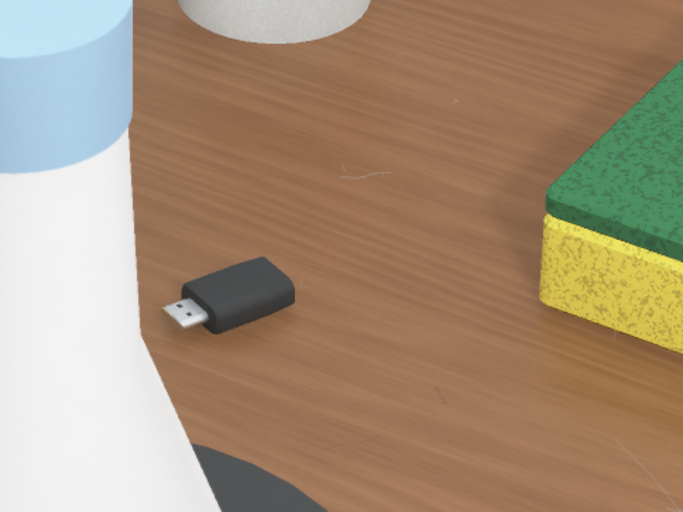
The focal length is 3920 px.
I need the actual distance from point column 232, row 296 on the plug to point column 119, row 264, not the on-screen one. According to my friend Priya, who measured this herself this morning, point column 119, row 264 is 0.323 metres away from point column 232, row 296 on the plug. The 3D distance between point column 232, row 296 on the plug and point column 119, row 264 comes to 0.323 metres.
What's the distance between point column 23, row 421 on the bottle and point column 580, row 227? Going straight from point column 23, row 421 on the bottle to point column 580, row 227 covers 0.331 metres.
